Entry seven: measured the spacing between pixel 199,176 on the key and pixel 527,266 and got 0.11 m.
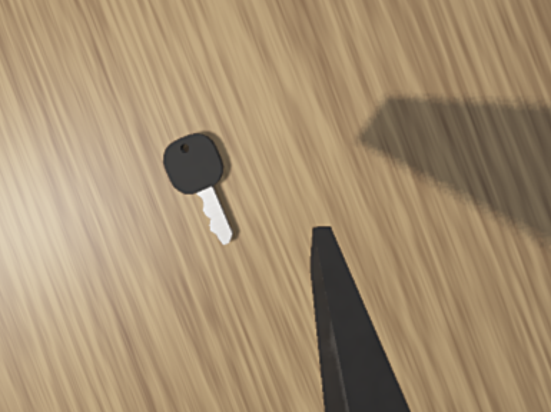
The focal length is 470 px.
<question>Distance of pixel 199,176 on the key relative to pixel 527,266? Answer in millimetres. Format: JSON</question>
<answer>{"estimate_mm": 110}</answer>
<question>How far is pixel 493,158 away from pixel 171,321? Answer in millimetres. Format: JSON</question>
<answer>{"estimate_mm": 126}</answer>
